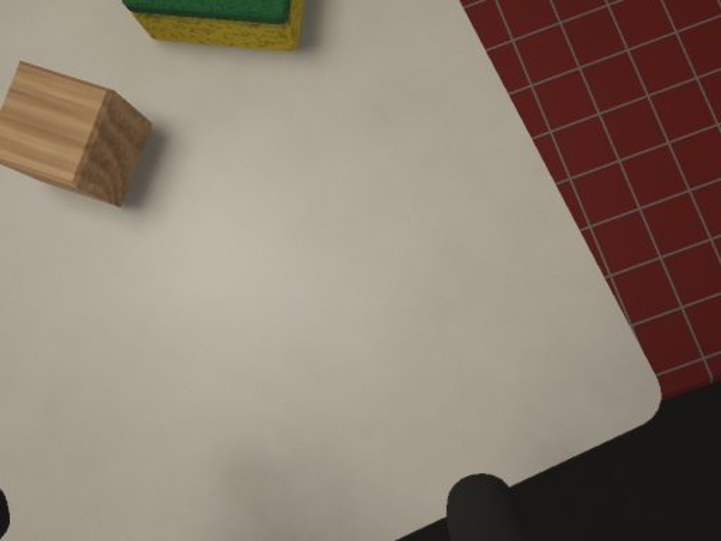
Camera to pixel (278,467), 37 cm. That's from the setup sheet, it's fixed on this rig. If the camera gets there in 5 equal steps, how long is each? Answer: 7.4 cm
